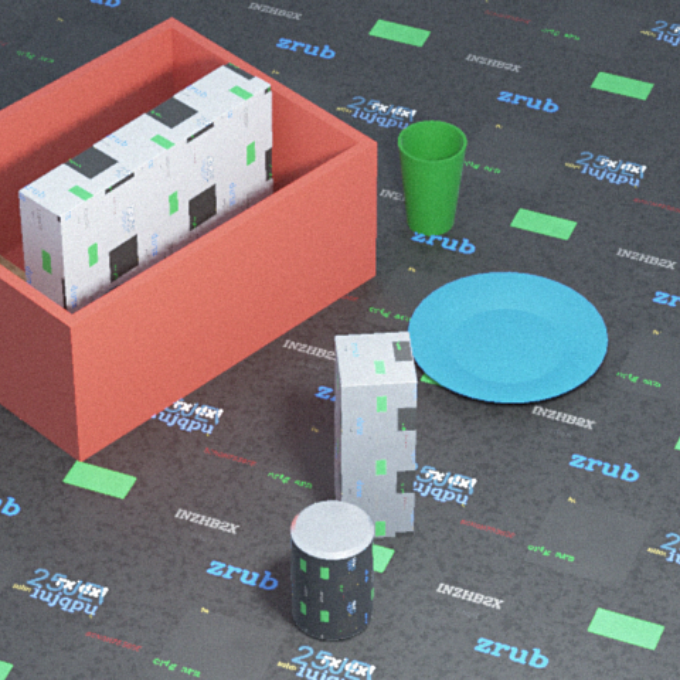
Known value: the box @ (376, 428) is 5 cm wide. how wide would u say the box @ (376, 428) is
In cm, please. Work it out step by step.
Actual span: about 5.0 cm, as given
Answer: 5.0 cm
